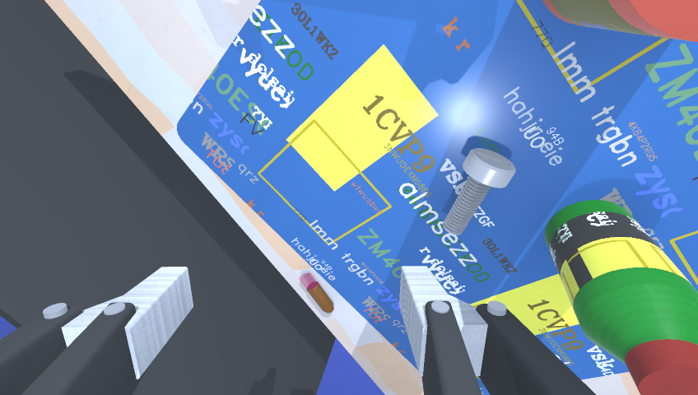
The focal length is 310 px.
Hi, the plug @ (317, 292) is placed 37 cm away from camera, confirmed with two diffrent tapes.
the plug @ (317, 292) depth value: 37 cm.
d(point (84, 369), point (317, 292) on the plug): 30.6 cm.
